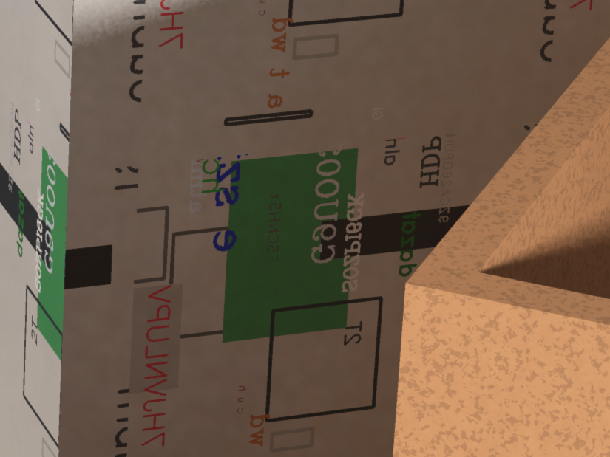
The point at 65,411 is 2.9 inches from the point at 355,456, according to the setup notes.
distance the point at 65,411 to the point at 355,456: 2.9 inches.
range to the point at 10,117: 36.1 inches.
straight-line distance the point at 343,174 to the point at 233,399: 2.3 inches.
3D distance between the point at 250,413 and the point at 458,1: 4.2 inches.
